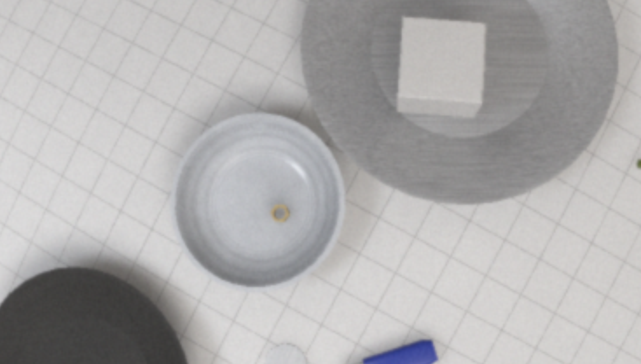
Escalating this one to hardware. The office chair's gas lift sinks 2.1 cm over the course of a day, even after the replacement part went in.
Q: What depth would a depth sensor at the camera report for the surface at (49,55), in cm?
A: 43.9
